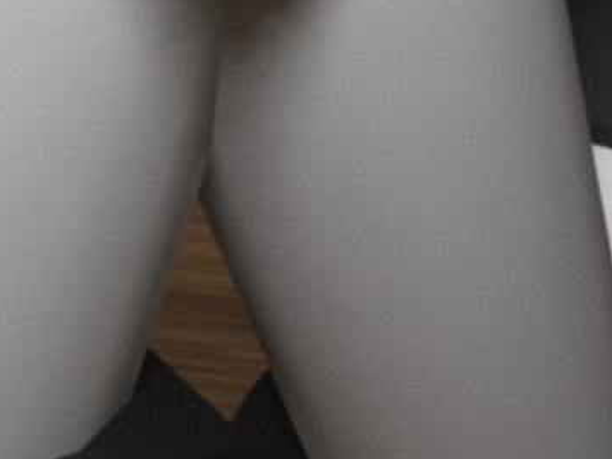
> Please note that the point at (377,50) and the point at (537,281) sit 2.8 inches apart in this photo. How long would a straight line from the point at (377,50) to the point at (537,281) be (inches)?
2.8 inches
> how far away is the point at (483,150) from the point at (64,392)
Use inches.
~2.7 inches
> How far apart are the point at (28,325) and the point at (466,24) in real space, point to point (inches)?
~2.8 inches
